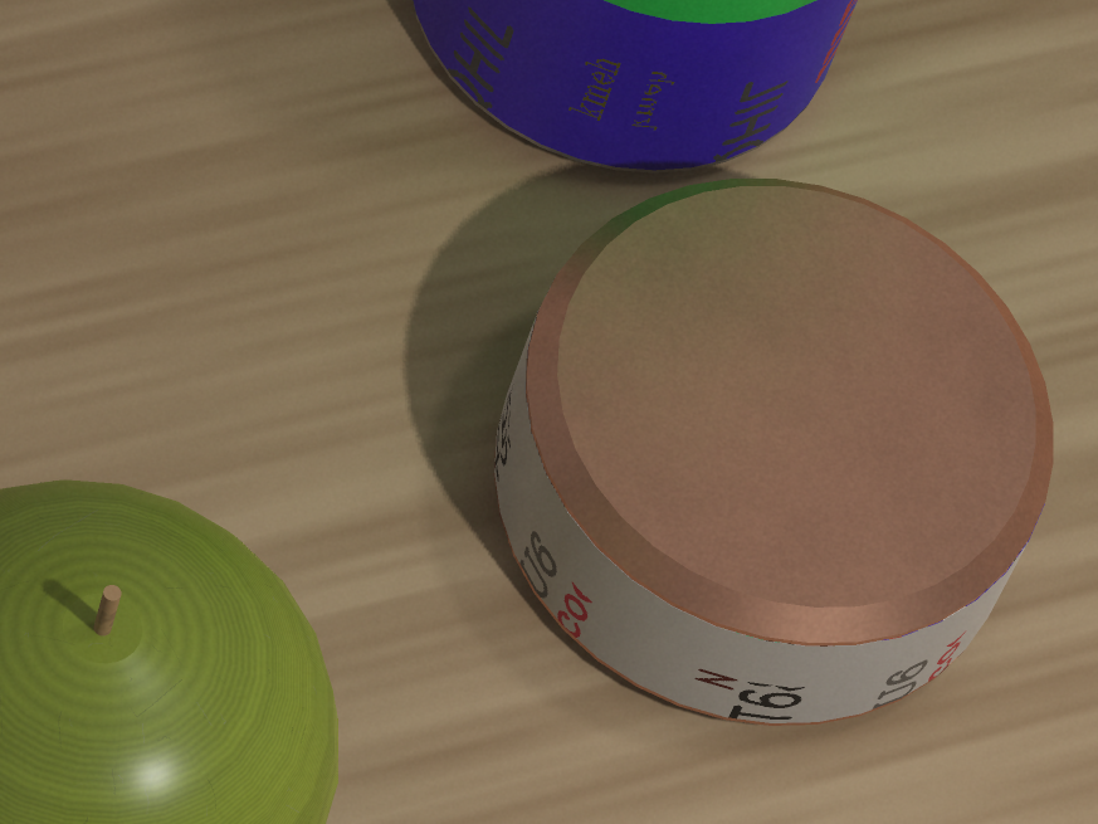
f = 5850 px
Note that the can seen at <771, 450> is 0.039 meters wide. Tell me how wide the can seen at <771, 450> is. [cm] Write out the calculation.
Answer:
Physical size ≈ 3.9 cm (your figure)
Answer: 3.9 cm
